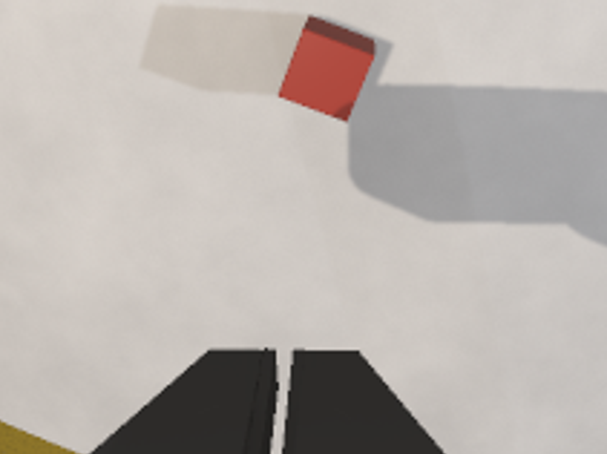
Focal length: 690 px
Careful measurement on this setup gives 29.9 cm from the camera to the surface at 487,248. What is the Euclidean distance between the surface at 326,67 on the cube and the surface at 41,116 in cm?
In the real scene, the surface at 326,67 on the cube and the surface at 41,116 are separated by 13.4 cm, point to point.

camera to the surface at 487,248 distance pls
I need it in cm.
The surface at 487,248 is at a depth of 29.9 cm.

